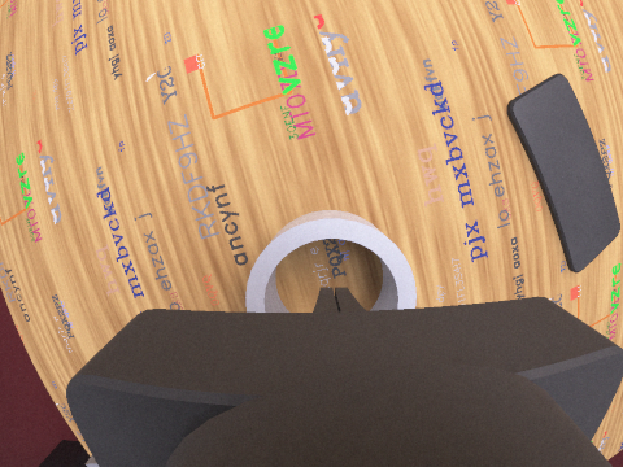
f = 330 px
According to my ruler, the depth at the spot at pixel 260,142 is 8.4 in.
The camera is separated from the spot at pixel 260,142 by 8.4 in.
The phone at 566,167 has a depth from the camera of 7.9 in.
